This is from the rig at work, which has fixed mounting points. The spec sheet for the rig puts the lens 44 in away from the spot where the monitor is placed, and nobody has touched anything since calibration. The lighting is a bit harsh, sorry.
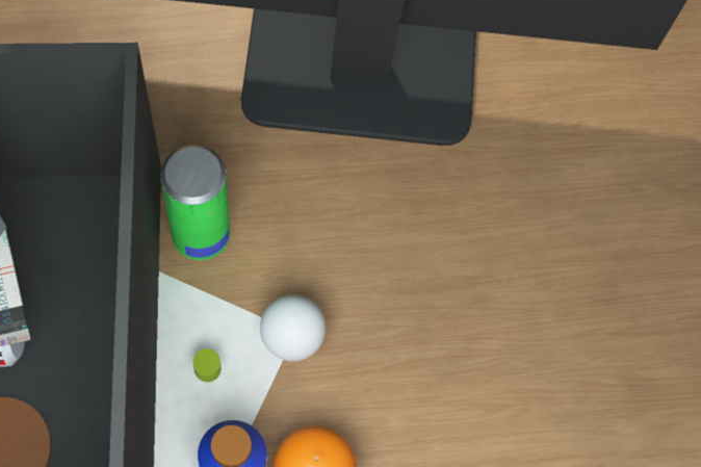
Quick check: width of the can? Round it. About 2 in.
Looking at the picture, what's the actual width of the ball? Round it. About 2 in.
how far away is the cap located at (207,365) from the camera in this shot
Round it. About 39 in.
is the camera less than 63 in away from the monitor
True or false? True.
